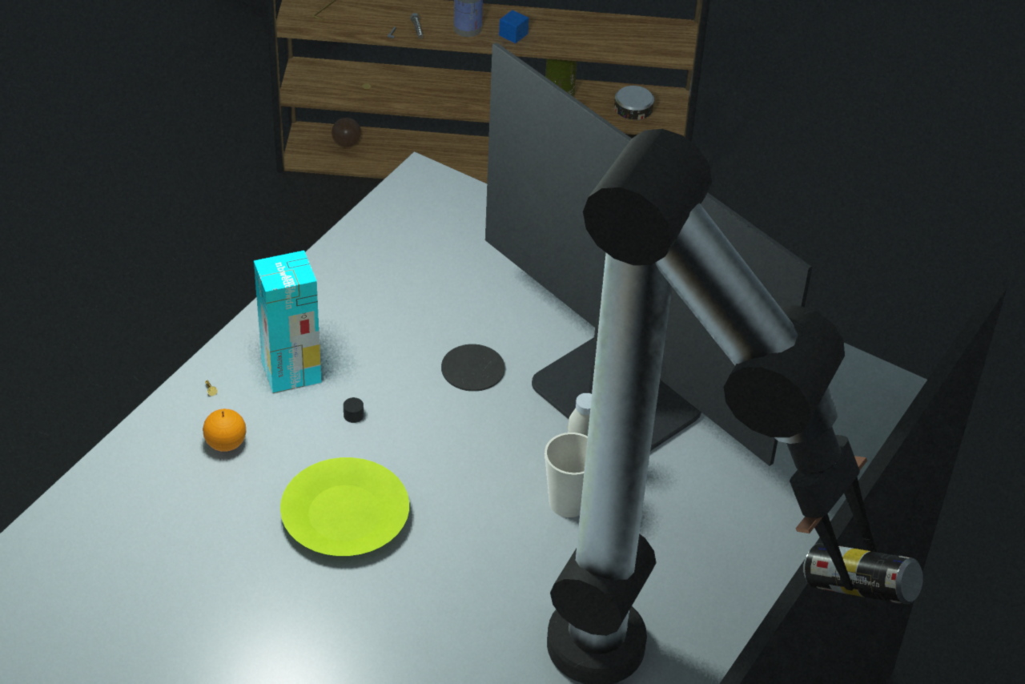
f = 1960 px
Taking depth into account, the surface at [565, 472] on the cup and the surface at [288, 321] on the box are 0.47 meters apart.
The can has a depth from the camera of 2.23 meters.
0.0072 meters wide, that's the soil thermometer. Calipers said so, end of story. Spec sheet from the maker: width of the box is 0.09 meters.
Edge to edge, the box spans 0.09 meters.
